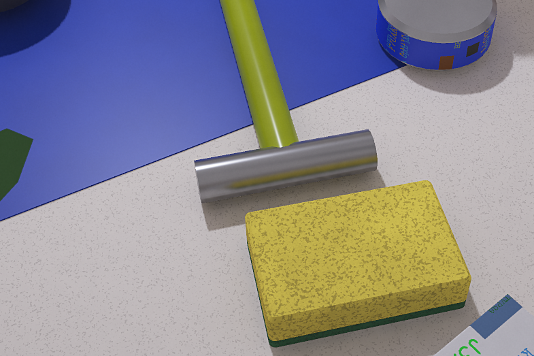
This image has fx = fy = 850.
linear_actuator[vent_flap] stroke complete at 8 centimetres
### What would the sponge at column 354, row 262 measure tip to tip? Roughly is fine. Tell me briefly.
It's about 11 centimetres long.

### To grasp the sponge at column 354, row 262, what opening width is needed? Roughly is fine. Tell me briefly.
The sponge at column 354, row 262: about 8 centimetres.

